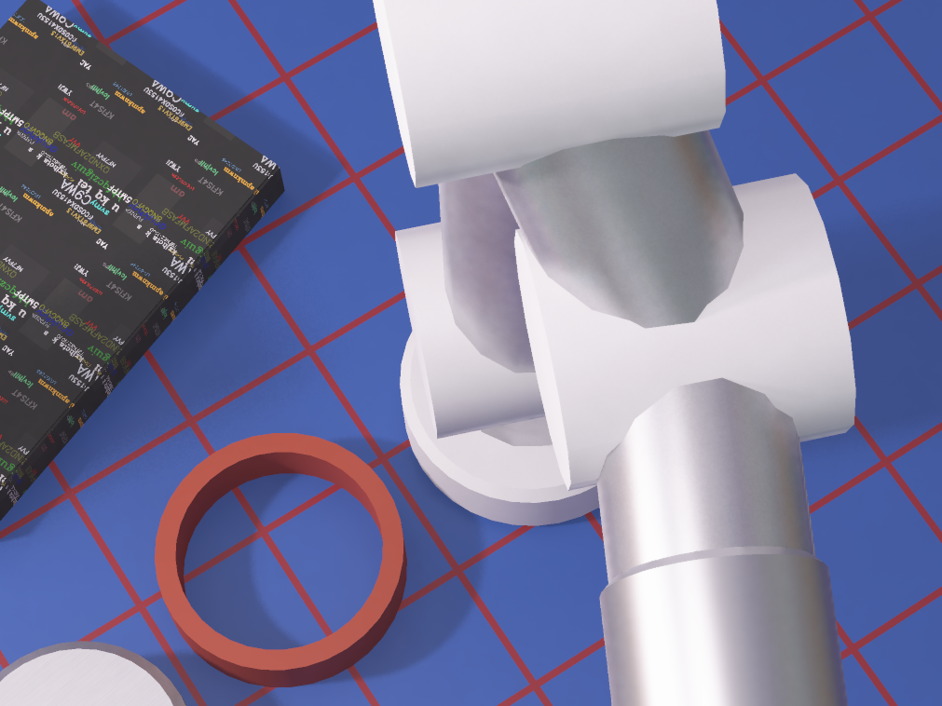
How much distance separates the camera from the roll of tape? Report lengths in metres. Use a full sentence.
The depth at the roll of tape is 1.088 meters.

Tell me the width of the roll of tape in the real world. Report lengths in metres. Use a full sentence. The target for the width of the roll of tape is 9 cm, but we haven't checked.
The span of the roll of tape from edge to edge is 0.091 meters.

